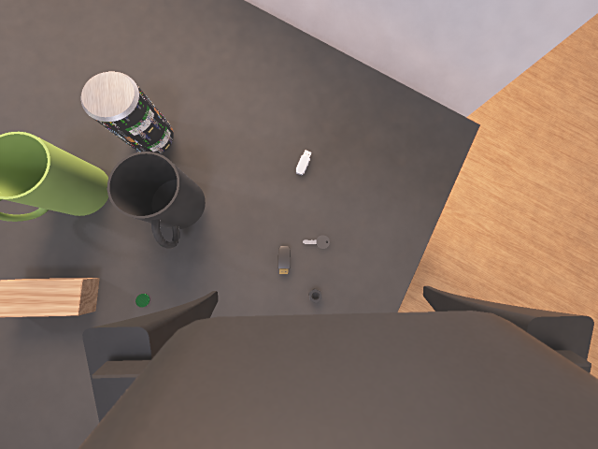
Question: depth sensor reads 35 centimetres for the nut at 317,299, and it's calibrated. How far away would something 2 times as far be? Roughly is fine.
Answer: 70 centimetres

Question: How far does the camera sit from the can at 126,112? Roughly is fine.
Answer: 28 centimetres

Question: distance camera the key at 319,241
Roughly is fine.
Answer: 37 centimetres

